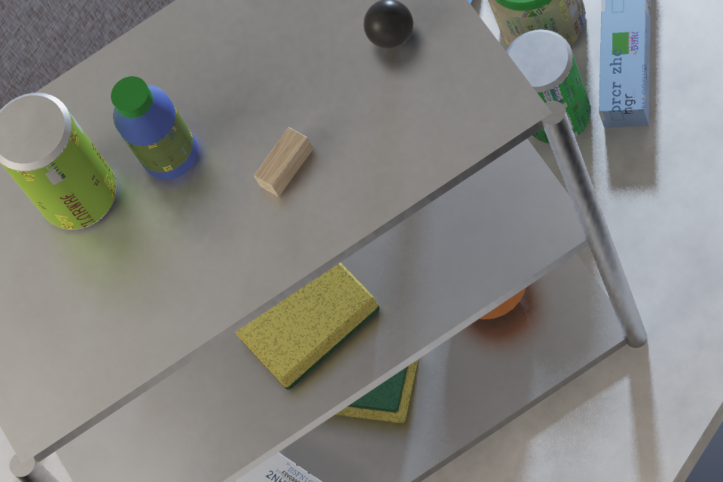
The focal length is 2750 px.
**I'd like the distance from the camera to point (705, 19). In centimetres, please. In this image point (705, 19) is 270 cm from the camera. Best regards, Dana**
270

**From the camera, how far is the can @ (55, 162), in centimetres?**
210

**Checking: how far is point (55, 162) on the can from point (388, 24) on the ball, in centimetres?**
29

